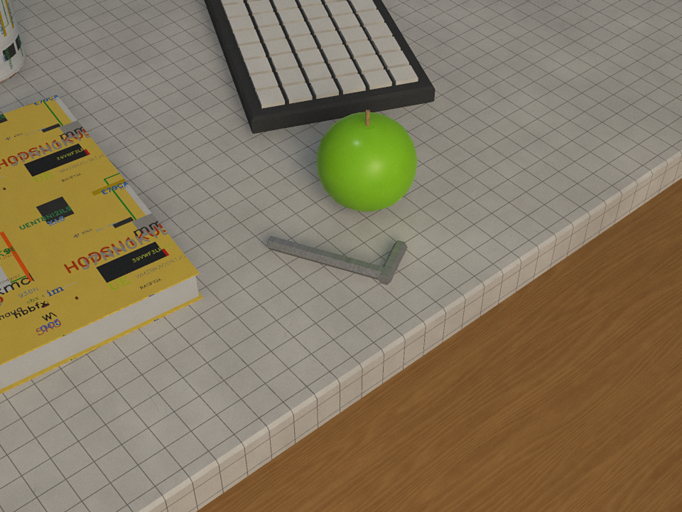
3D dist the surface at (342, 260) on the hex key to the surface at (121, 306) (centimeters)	12.8
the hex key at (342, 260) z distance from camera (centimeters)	57.1
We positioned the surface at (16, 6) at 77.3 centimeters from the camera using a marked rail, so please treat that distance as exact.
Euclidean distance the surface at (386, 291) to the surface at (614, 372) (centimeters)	106.2
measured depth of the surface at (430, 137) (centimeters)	65.7
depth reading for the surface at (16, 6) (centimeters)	77.3
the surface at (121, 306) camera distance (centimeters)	52.3
